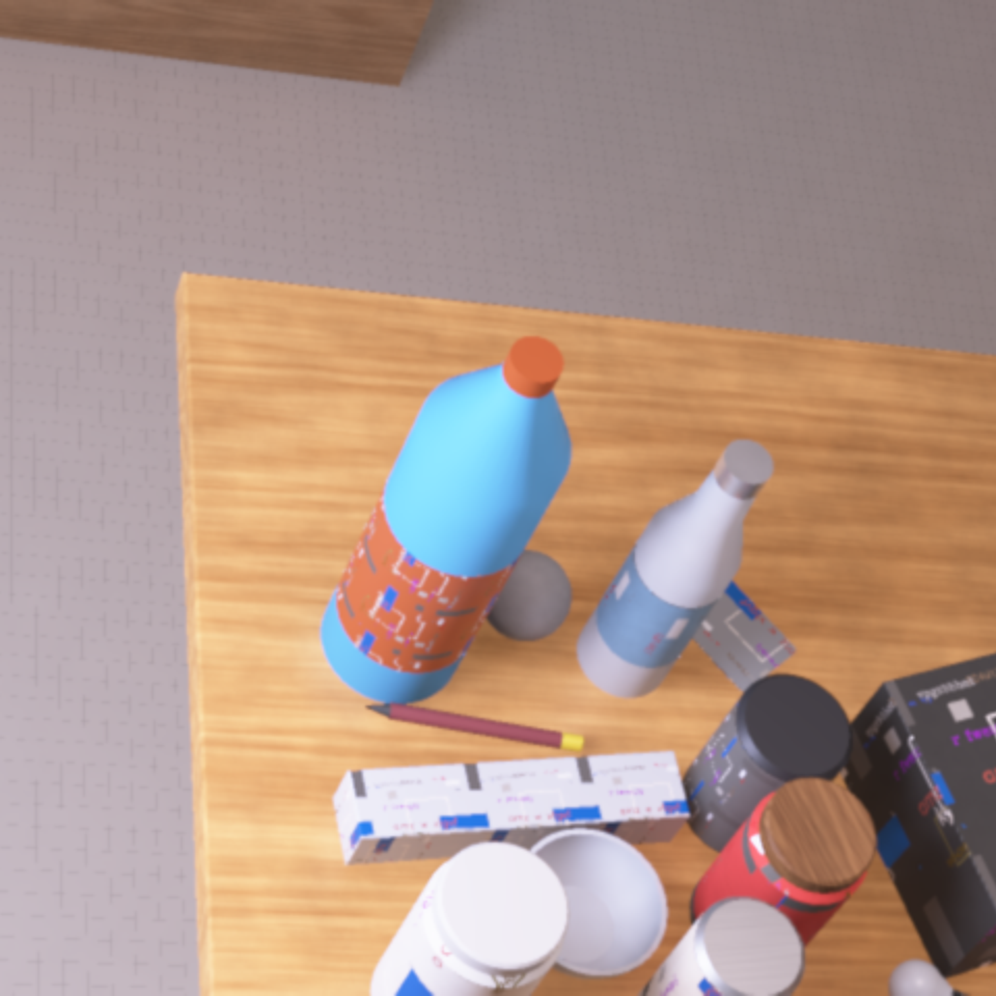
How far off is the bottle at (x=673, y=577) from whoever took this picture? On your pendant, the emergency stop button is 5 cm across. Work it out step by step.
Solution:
Actual size ≈ 5.8 cm
Opposite edges: (640, 540), (721, 594)
Size in the image = √((721 − 640)² + (594 − 540)²) = 97 px
Focal length ≈ 3040 px
Depth = focal length × actual size / size in the image = 3040 × 5.8 / 97 = 181.8 cm
